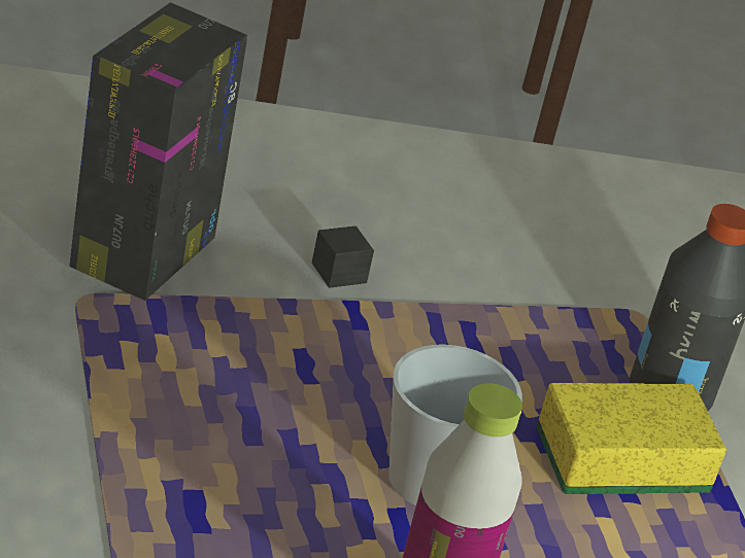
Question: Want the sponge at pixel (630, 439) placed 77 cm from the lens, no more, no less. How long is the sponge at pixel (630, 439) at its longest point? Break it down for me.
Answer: Distance ≈ 133.4 cm
Edges: (541, 438), (720, 438)
Apparent size = 720 - 541 = 179 px
Focal length ≈ 2000 px
Actual size = distance × apparent size / focal length = 133.4 × 179 / 2000 = 11.9 cm
